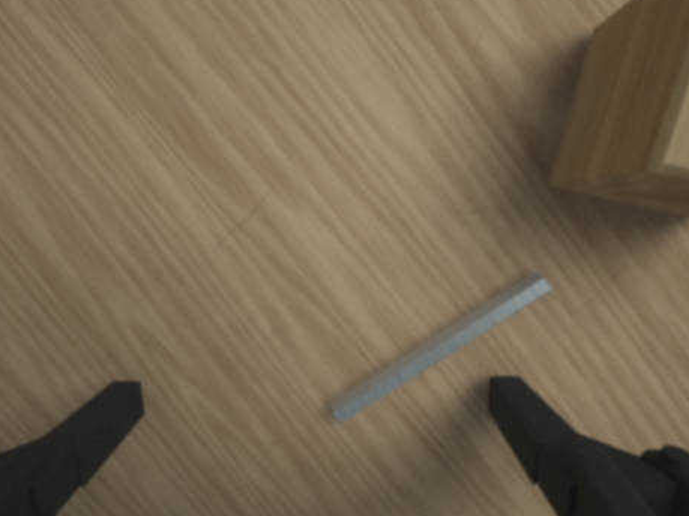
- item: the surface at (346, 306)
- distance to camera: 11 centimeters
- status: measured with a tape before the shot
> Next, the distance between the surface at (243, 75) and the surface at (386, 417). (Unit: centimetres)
10.1 cm
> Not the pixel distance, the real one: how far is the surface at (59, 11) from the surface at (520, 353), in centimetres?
15.3 cm
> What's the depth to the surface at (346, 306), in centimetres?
11 cm
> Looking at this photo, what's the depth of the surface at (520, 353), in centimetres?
11 cm
